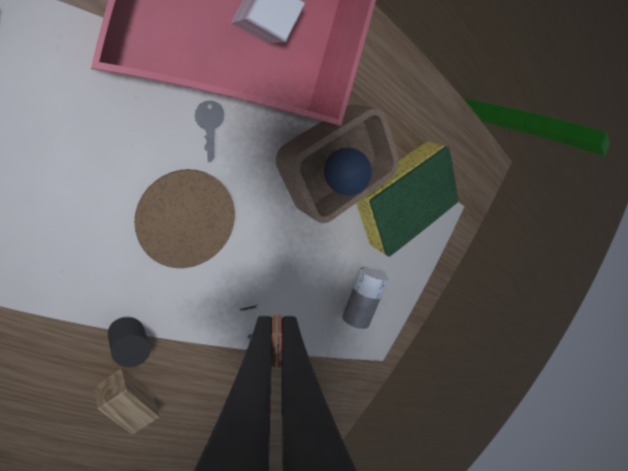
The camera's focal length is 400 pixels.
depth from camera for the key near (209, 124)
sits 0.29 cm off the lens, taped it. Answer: That 0.29 cm doesn't fit this picture. I'd estimate 0.294 m.
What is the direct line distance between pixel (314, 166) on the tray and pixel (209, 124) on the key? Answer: Somewhere around 0.105 m.
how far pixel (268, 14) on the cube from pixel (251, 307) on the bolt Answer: About 0.261 m apart.
